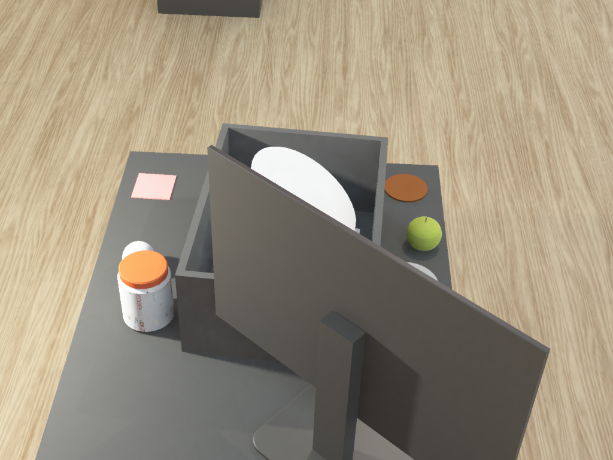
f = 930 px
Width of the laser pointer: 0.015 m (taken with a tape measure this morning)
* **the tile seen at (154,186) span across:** 0.07 m
